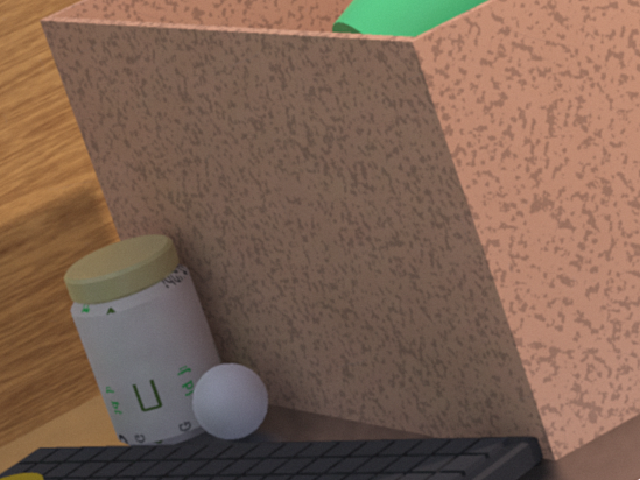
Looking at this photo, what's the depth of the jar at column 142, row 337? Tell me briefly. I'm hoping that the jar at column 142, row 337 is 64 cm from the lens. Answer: Looks like 235 cm.
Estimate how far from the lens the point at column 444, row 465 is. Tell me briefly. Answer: I'd say 215 cm.
